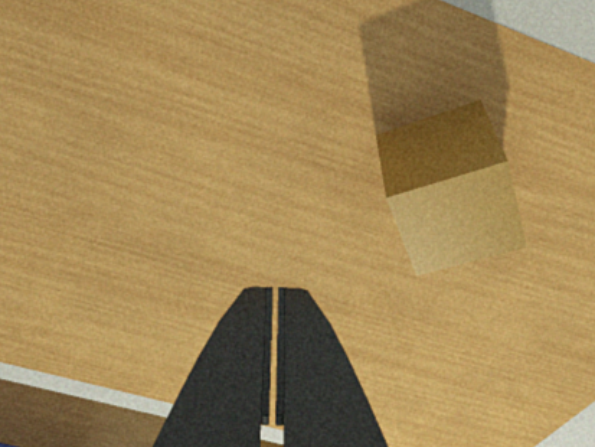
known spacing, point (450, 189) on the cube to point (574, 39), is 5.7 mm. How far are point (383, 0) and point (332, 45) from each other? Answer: Around 1.9 centimetres.
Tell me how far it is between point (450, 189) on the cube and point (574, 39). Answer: That 5.7 mm doesn't fit this picture. I'd estimate 5.7 centimetres.
